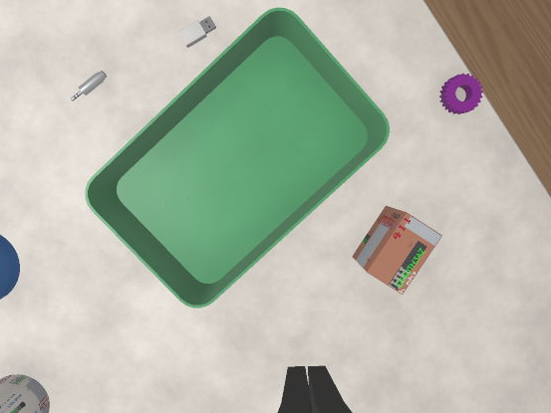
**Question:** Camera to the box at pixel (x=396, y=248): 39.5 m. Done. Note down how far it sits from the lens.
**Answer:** I think there's been a mix-up: it looks like 39.5 centimeters, not 39.5 m.

